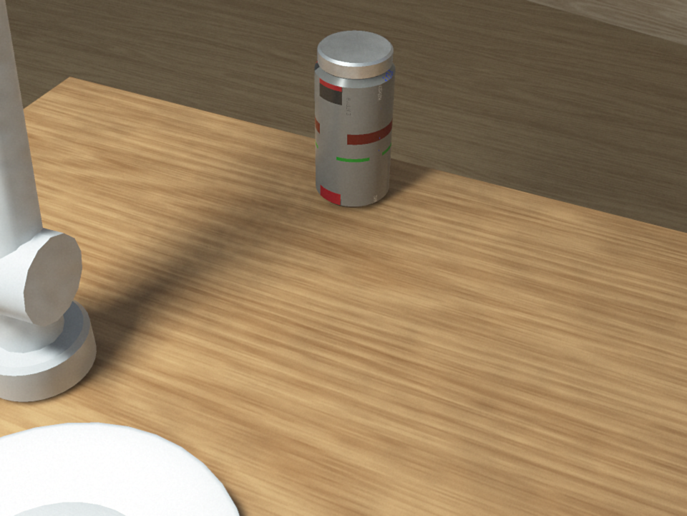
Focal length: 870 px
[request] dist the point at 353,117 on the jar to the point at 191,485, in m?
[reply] approximately 0.336 m
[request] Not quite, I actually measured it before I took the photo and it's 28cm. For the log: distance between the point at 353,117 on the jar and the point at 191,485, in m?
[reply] 0.28 m
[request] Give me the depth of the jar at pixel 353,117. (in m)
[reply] approximately 0.61 m
